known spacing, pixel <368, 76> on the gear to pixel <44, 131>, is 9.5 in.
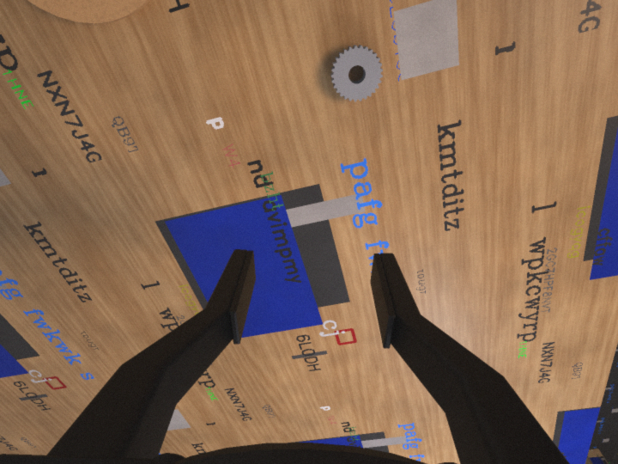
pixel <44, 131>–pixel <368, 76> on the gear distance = 9.5 in
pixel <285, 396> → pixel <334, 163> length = 11.6 in
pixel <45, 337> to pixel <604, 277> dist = 22.1 in
